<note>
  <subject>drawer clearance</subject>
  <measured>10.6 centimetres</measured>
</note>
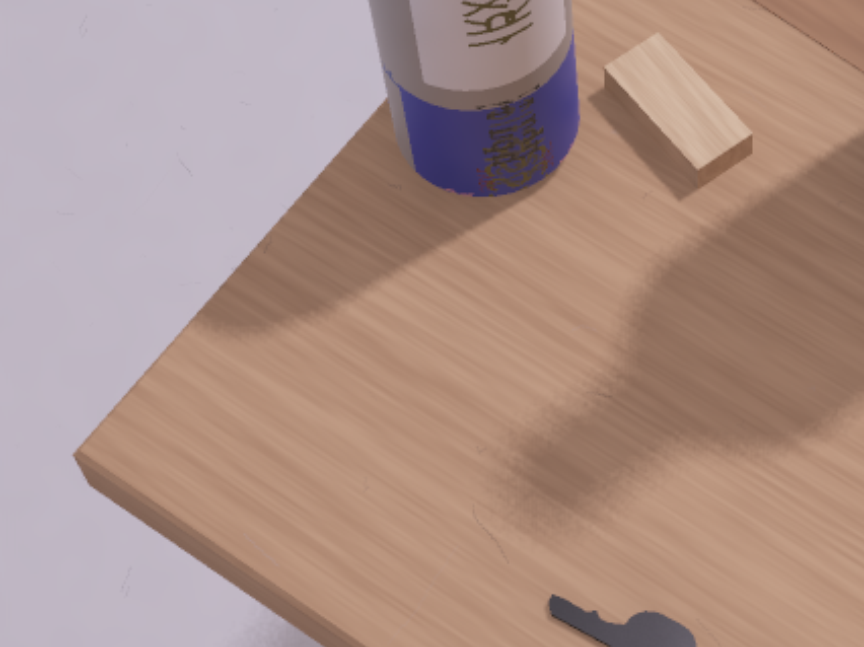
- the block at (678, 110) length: 5.6 centimetres
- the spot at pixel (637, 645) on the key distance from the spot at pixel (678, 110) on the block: 19.1 centimetres
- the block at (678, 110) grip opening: 2.7 centimetres
